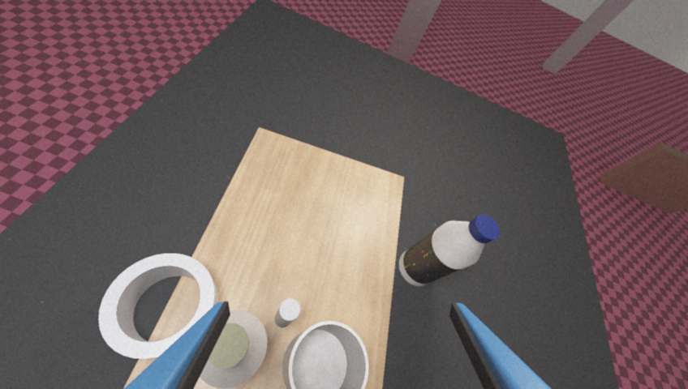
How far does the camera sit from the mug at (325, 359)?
35cm.
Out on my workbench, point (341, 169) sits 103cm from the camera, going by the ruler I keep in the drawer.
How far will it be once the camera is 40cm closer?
63cm.
